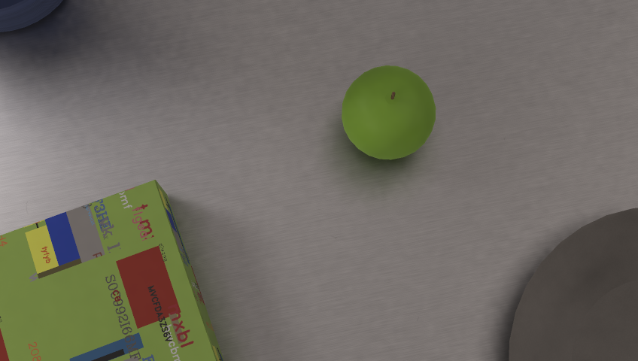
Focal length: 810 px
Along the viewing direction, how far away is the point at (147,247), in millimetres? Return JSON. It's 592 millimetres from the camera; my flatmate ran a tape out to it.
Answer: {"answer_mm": 592}
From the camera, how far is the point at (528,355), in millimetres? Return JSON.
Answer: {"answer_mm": 605}
